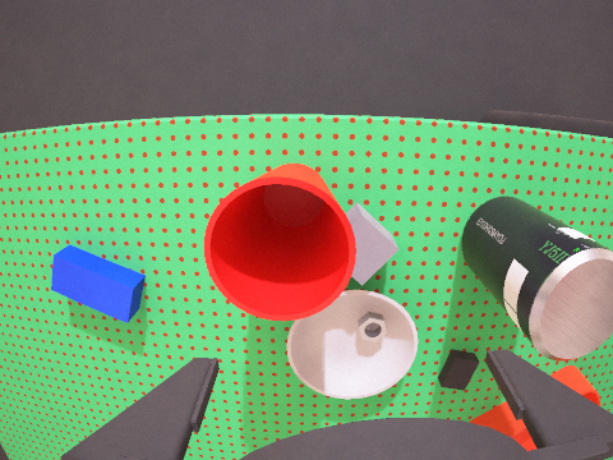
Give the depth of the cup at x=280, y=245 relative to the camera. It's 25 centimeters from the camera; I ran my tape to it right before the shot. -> 25 centimeters.
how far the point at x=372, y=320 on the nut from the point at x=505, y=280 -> 10.8 centimeters.
